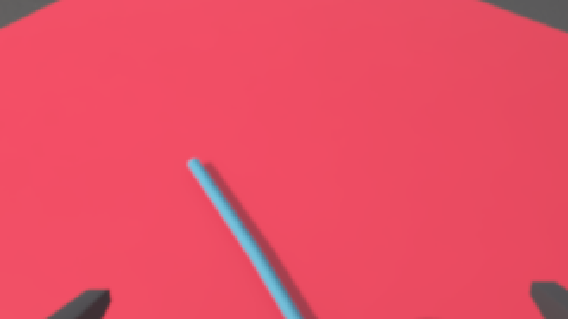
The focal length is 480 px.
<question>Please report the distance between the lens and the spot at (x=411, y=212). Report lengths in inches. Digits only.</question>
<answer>9.2</answer>
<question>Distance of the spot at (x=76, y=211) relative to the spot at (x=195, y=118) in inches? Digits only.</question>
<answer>3.1</answer>
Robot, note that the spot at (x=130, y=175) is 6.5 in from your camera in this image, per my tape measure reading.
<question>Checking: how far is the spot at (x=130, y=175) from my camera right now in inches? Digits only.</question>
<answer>6.5</answer>
